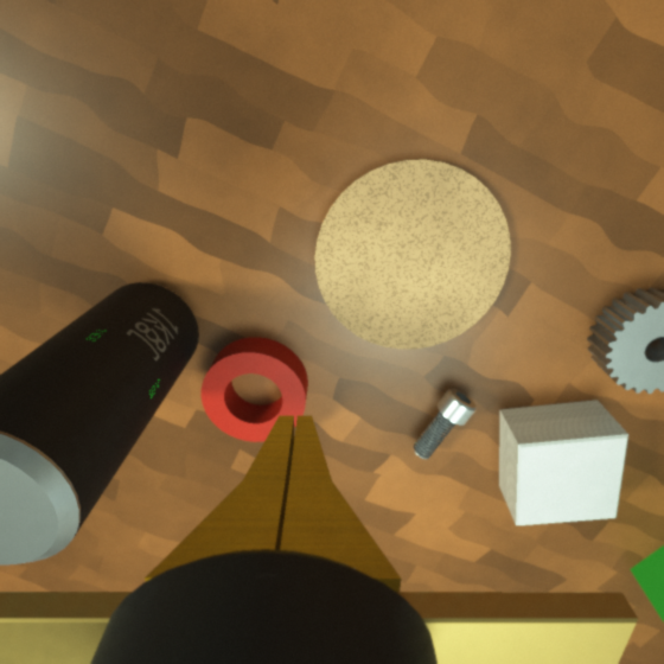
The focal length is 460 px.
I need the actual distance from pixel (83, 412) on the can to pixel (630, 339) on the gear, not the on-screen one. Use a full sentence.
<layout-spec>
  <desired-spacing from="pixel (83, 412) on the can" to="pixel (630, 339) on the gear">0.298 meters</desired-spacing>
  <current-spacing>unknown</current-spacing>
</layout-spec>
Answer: From pixel (83, 412) on the can to pixel (630, 339) on the gear it is 0.243 meters.
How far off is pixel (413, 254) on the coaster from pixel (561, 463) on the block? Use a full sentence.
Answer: Measured in 3D, the distance from pixel (561, 463) on the block to pixel (413, 254) on the coaster is 0.135 meters.
